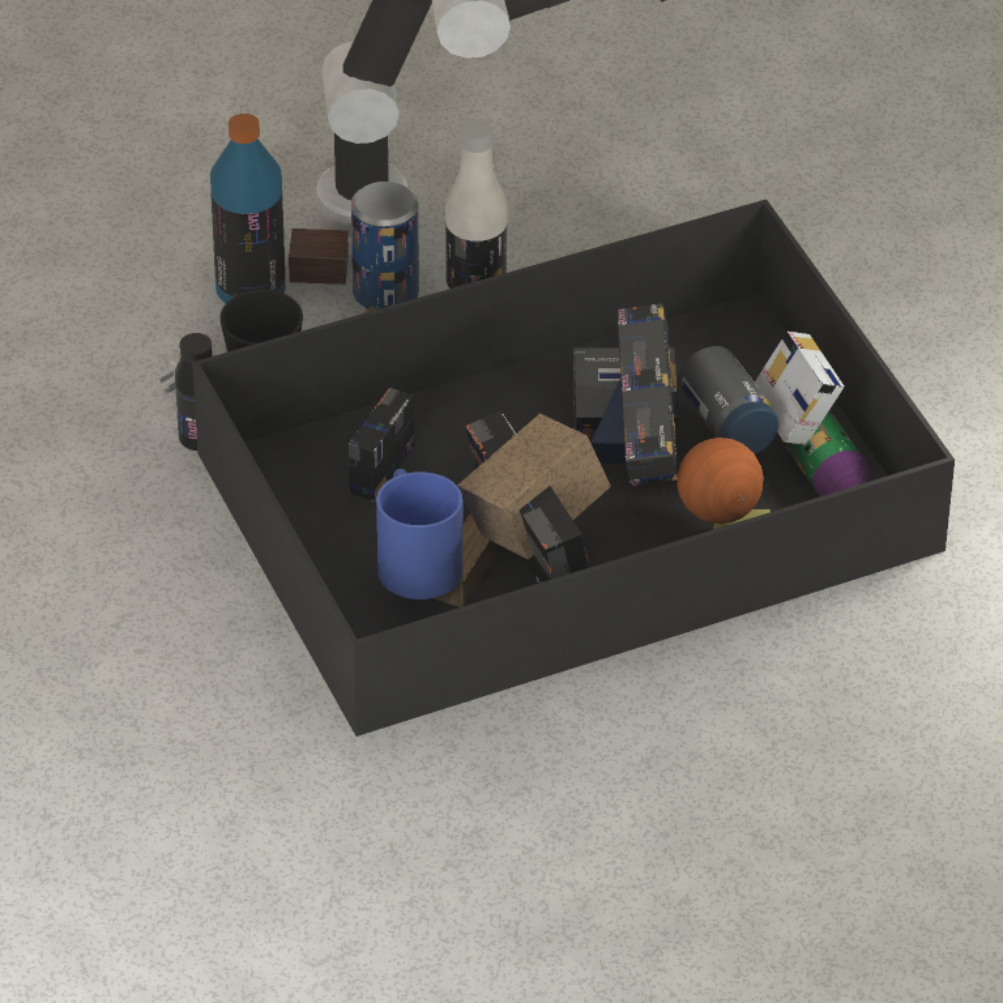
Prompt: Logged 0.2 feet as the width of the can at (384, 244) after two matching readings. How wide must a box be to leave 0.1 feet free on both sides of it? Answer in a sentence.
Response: It works out to 0.4 feet.

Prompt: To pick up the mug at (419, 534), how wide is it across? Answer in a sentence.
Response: The true width of the mug at (419, 534) is 0.2 feet.

